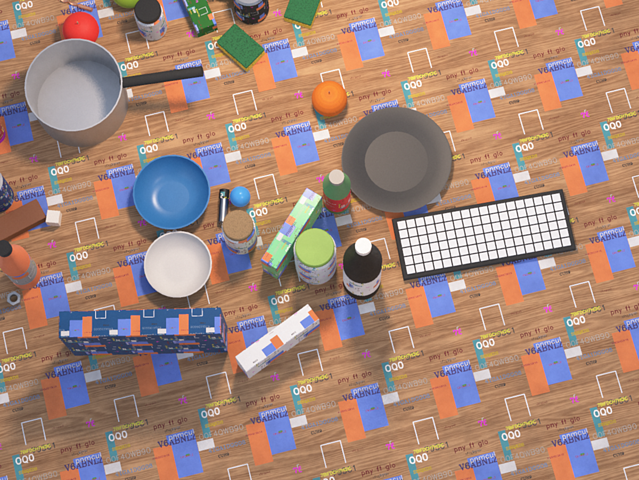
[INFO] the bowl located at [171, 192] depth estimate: 3.33 m.
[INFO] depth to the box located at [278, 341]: 3.16 m.
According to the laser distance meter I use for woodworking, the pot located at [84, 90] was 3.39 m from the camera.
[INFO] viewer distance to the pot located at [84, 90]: 3.39 m.
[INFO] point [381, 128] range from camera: 3.35 m.
